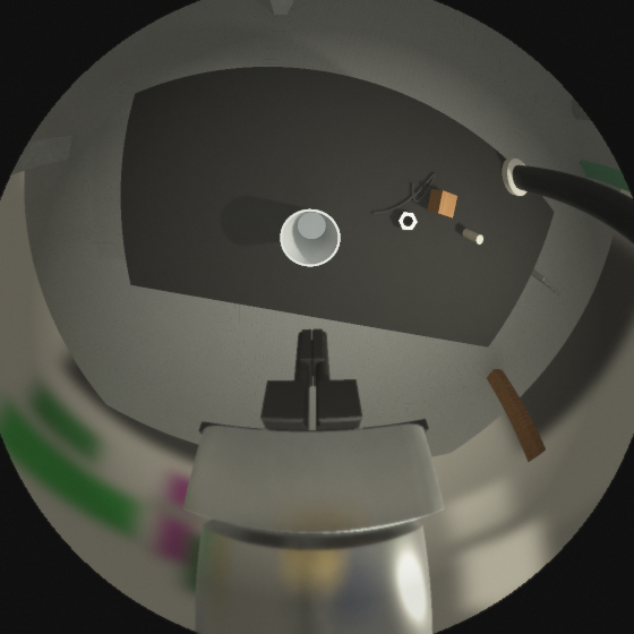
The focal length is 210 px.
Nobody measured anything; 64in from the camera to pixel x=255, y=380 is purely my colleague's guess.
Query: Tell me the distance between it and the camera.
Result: 75.2in.
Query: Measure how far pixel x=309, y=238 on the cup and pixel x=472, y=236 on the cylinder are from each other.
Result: 12.7in.
